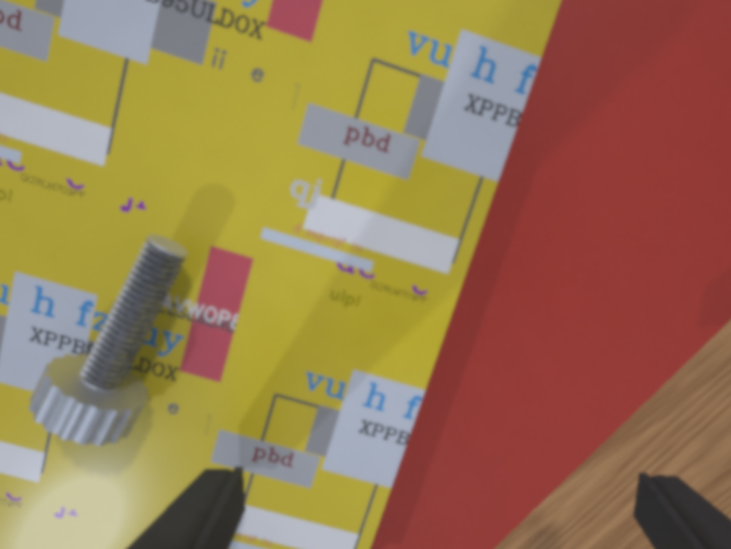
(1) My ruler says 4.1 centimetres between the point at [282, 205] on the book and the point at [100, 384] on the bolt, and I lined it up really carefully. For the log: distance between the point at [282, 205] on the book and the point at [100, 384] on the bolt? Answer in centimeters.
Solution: Taking depth into account, the point at [282, 205] on the book and the point at [100, 384] on the bolt are 4.1 centimetres apart.
